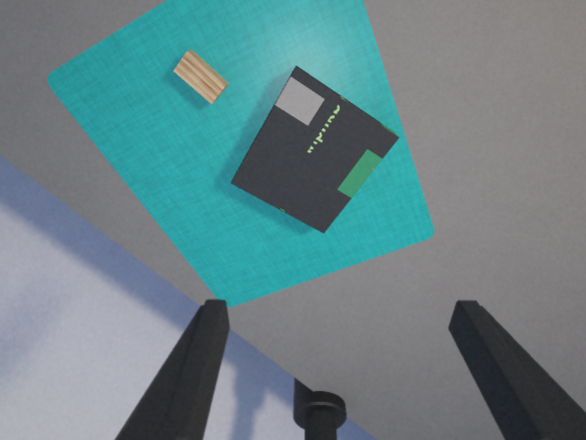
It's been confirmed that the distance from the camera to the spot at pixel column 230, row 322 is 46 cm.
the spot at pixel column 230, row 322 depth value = 46 cm.
